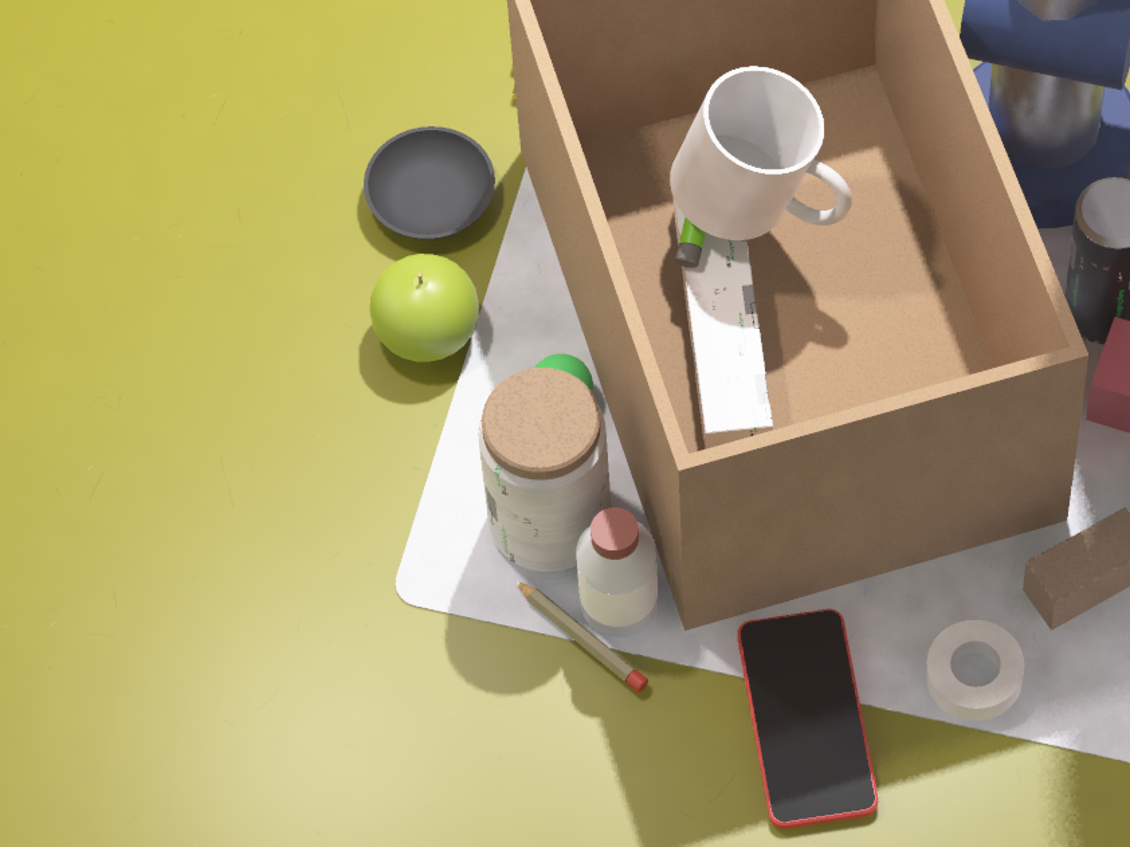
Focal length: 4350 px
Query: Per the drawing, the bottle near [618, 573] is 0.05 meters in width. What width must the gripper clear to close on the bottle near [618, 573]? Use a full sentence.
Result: In reality, the bottle near [618, 573] is 0.05 meters wide.
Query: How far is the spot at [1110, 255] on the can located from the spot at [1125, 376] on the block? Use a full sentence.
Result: The direct distance between the spot at [1110, 255] on the can and the spot at [1125, 376] on the block works out to 0.09 meters.
